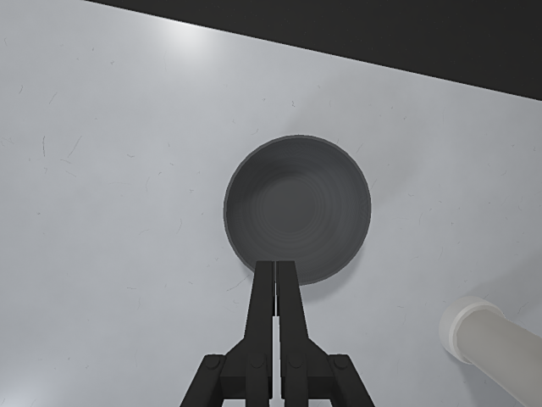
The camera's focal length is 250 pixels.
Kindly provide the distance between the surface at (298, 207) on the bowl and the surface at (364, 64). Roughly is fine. Estimated: 19 cm.
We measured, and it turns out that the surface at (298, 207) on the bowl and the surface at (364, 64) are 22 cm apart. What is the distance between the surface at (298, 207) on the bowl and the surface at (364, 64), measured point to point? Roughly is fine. 22 cm
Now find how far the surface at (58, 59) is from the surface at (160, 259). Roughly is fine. Straight line: 27 cm.
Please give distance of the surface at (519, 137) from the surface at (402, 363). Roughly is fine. Straight line: 40 cm.
